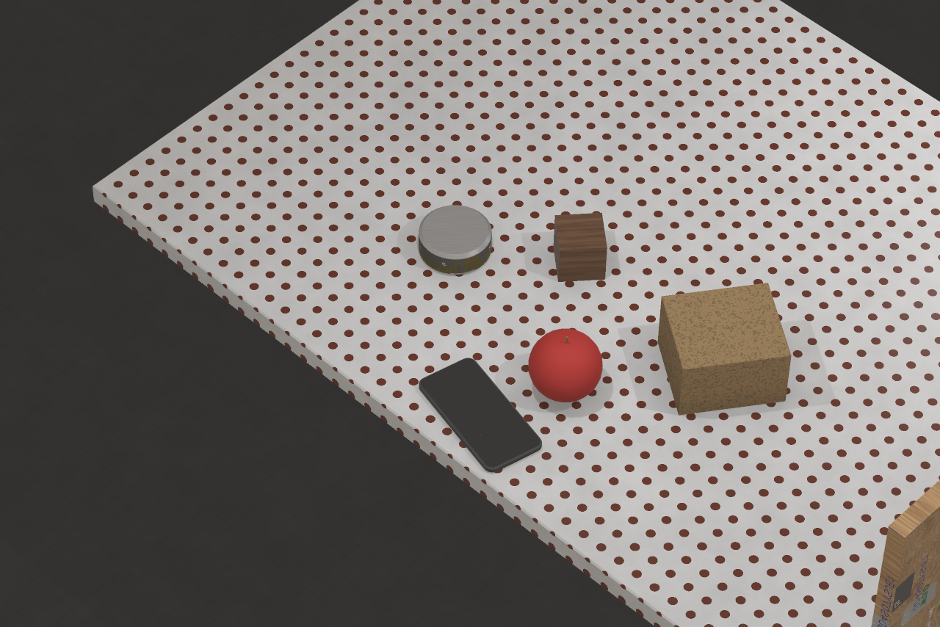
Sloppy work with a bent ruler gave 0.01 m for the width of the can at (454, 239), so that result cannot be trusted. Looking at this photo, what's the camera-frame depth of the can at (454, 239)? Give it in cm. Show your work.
Real size ≈ 8.4 cm
Edges: (418, 239), (491, 239)
Size in the image = 491 - 418 = 73 px
Focal length ≈ 3420 px
Depth = focal length × real size / size in the image = 3420 × 8.4 / 73 = 393.5 cm
